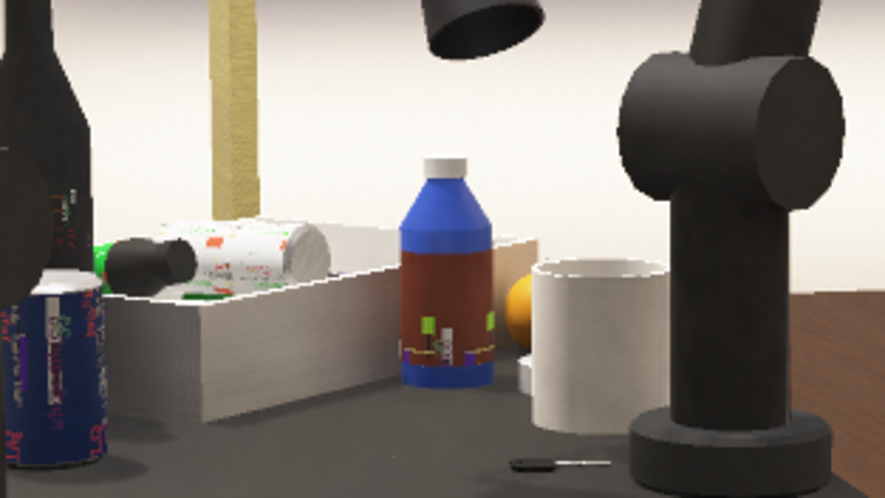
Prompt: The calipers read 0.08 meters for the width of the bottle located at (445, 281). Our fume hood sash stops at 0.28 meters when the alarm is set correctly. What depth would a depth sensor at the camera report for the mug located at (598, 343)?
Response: 2.3 meters

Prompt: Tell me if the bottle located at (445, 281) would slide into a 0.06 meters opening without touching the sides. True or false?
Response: false

